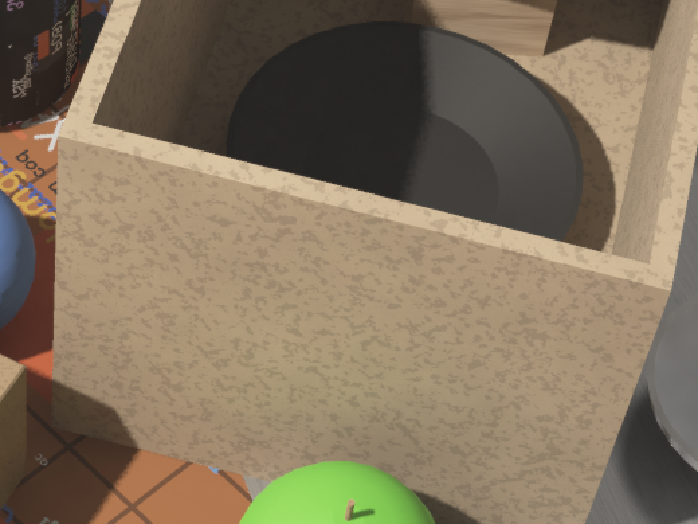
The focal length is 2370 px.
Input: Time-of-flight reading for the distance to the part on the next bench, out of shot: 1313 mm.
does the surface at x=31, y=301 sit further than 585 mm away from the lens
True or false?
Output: True.
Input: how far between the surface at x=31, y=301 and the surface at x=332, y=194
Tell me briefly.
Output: 210 mm or so.
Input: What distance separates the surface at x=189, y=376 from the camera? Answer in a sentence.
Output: I'd estimate 844 mm.
